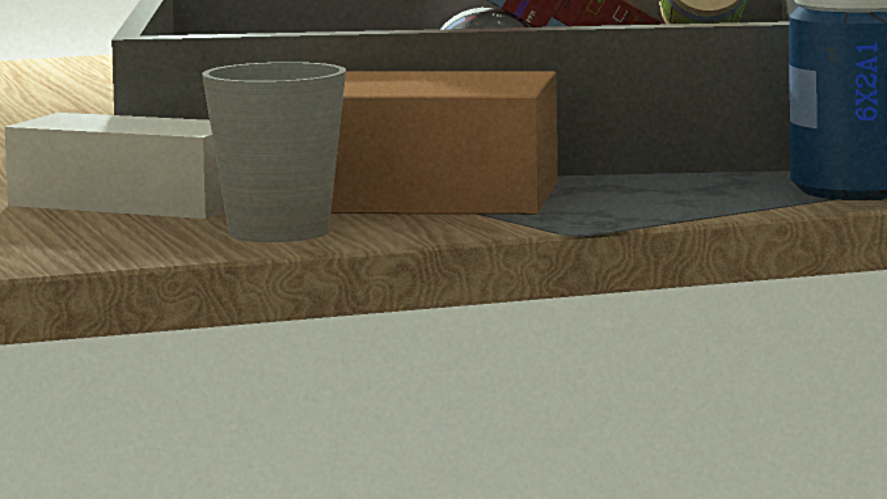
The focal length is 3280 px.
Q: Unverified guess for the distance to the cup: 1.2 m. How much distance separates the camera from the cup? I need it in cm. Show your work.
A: True span ≈ 5.6 cm
Edges: (215, 151), (337, 151)
Span in the image = 337 − 215 = 122 px
Distance from the camera = focal length × true span ÷ span in the image = 3280 × 5.6 ÷ 122 = 150.6 cm
